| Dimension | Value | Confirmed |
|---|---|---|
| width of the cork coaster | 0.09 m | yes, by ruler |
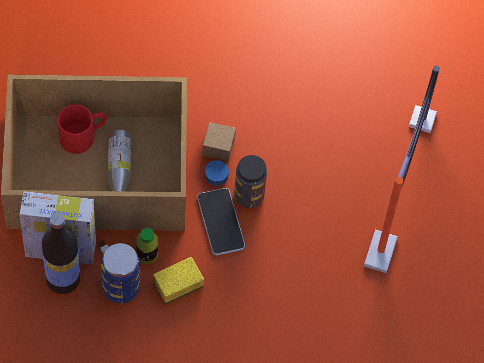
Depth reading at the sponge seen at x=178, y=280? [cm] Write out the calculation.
Real size ≈ 7.0 cm
Opposite edges: (171, 266), (185, 294)
Size in pixels = √((185 − 171)² + (294 − 266)²) = 31 px
Focal length ≈ 1880 px
Depth = focal length × real size ÷ size in pixels = 1880 × 7.0 ÷ 31 = 424.5 cm
